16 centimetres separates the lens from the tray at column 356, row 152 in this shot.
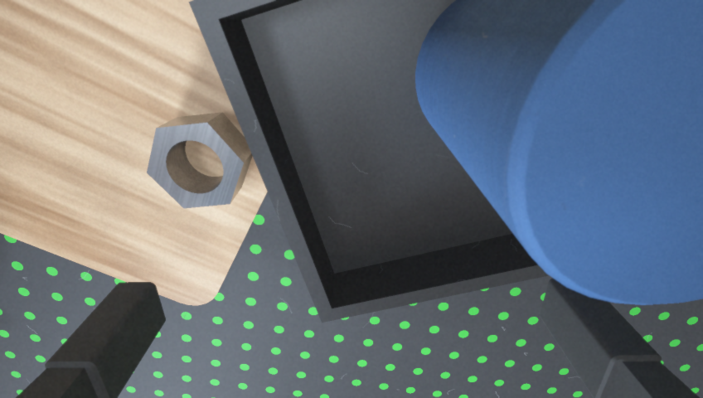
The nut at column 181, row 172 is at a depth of 16 centimetres.
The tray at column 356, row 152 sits 16 centimetres from the camera.
